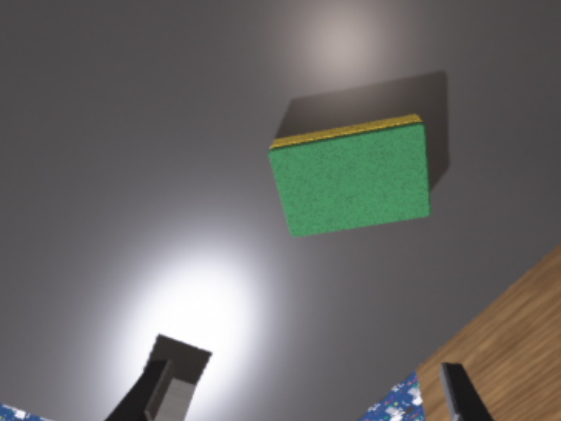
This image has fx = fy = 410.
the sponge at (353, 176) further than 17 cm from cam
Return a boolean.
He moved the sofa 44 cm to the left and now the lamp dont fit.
True
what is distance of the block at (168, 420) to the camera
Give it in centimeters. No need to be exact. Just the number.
37
